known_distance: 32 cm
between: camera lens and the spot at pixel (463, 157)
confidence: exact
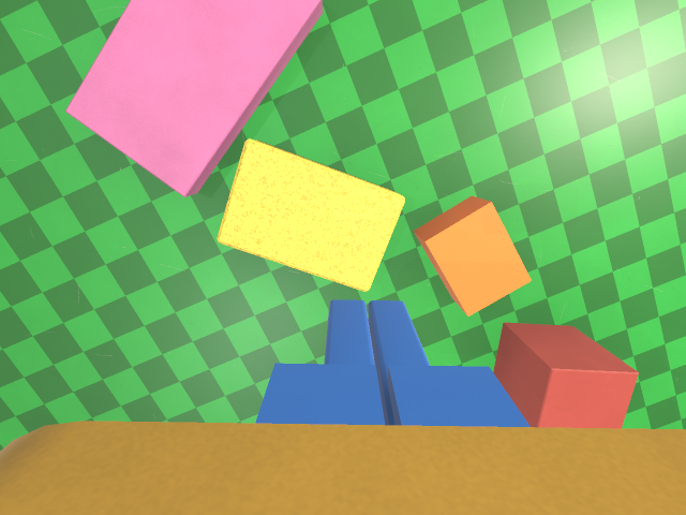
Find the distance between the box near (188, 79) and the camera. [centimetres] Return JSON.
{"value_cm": 26.7}
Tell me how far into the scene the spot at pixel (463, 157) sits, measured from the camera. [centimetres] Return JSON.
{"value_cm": 32}
